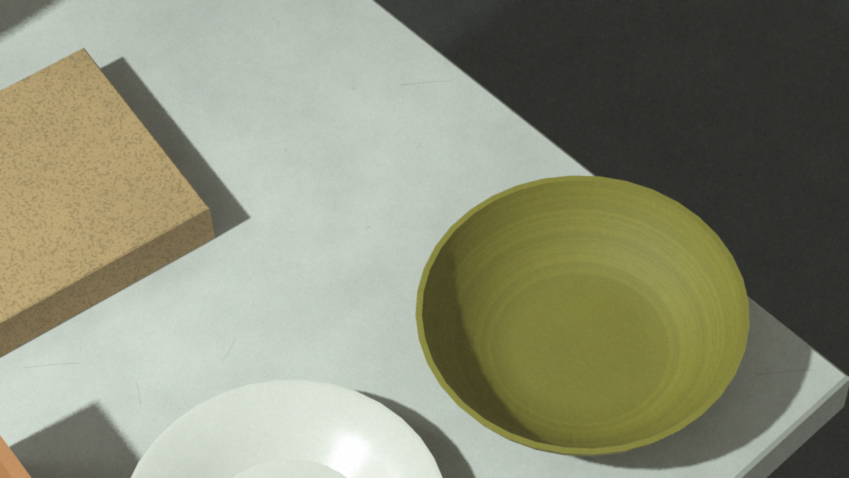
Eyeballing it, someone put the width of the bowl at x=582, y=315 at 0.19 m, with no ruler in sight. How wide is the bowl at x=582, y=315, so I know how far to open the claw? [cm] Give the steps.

Distance from the camera ≈ 103.1 cm
Edge pixels: (415, 315), (749, 315)
Size in pixels = 749 - 415 = 334 px
Focal length ≈ 2240 px
Real size = distance from the camera · size in pixels / focal length = 103.1 · 334 / 2240 = 15.4 cm
